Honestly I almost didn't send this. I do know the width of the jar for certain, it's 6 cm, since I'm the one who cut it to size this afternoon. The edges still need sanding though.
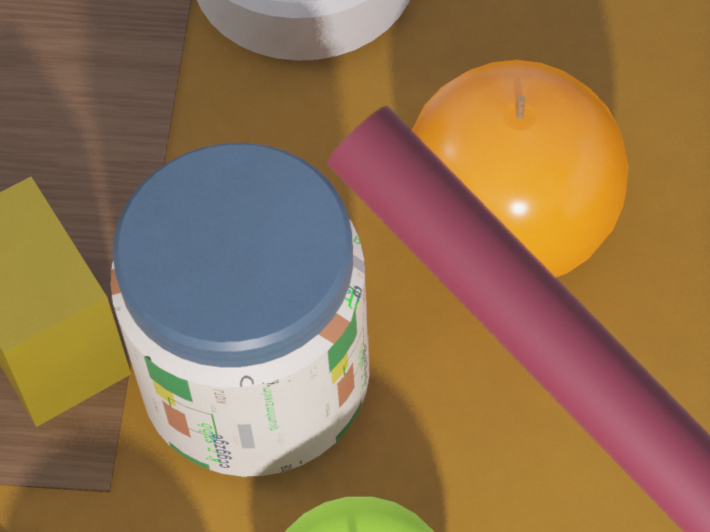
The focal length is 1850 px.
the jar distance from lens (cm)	43
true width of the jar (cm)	6
